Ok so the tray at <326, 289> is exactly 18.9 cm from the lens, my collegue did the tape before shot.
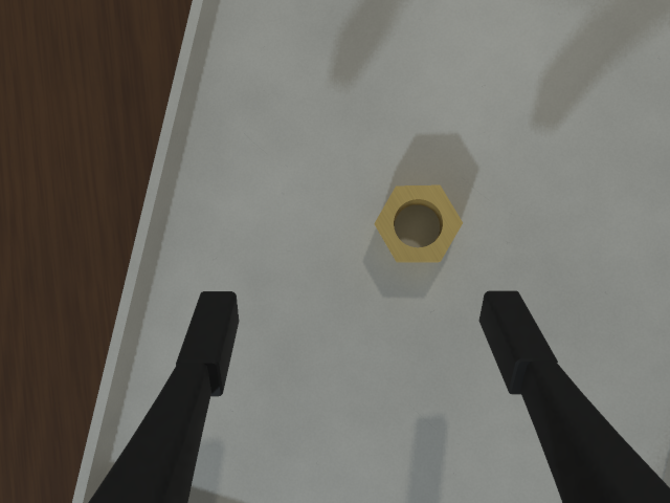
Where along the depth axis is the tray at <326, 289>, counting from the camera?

18.9 cm.

